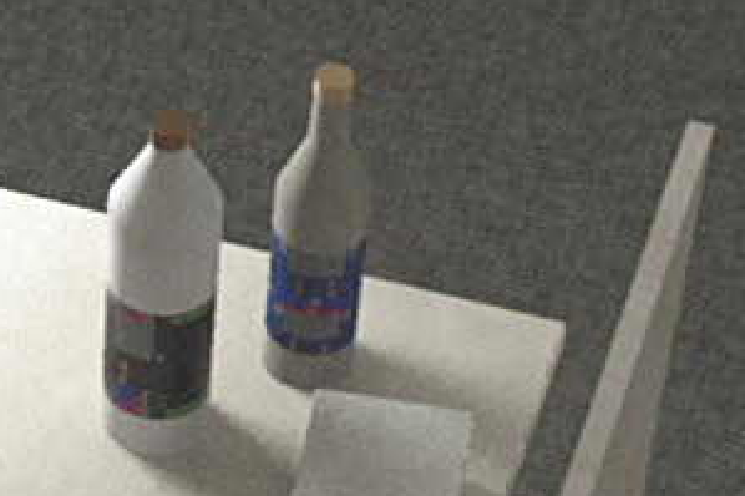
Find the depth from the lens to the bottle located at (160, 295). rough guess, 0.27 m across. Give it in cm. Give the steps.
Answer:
True size ~ 8.5 cm
Edge pixels: (106, 279), (216, 286)
Size in the image = sqrt((216 - 106)**2 + (286 - 279)**2) = 110 px
Focal length ~ 3720 px
Depth = focal length * true size / size in the image = 3720 * 8.5 / 110 = 287.5 cm
